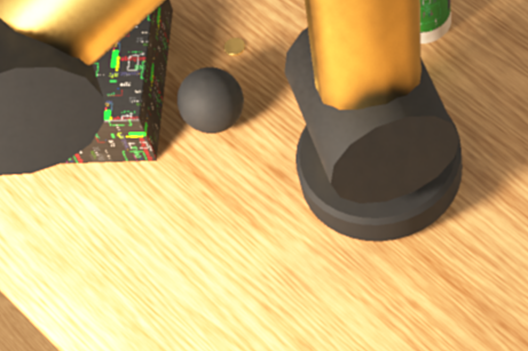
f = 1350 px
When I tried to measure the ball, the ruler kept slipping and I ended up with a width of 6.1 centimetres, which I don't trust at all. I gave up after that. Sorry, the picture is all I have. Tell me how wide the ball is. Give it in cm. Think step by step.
Depth ≈ 114.0 cm
Opposite edges: (178, 100), (243, 100)
Size in the image = 243 - 178 = 65 px
True size = depth * size in the image / focal length = 114.0 * 65 / 1350 = 5.5 cm
